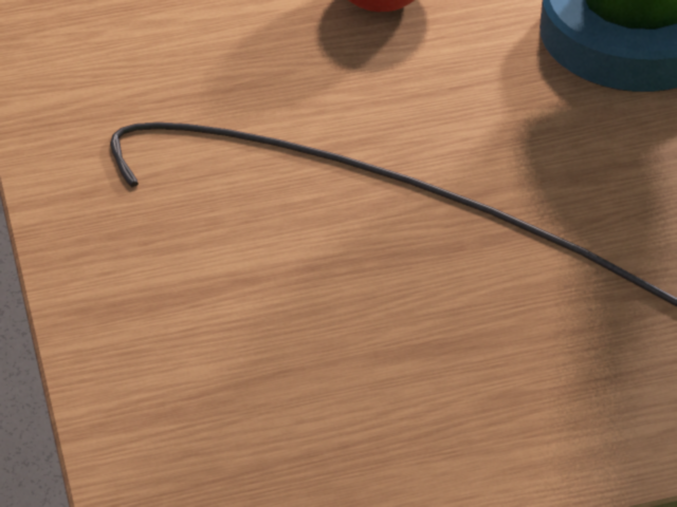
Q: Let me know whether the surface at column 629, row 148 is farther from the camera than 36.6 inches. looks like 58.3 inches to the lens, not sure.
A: Yes.
